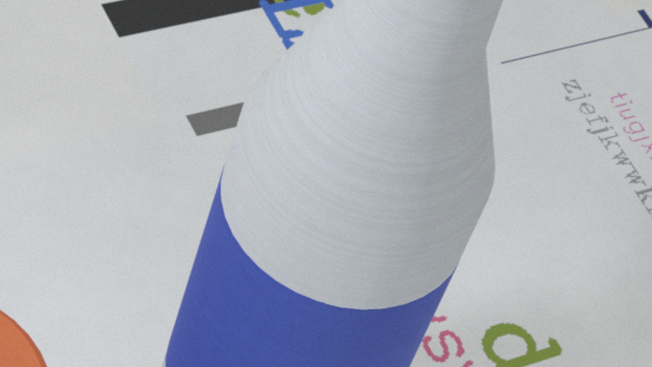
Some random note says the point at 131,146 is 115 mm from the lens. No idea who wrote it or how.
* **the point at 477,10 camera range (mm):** 430
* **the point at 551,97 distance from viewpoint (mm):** 701
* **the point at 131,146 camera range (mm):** 646
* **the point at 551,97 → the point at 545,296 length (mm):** 83
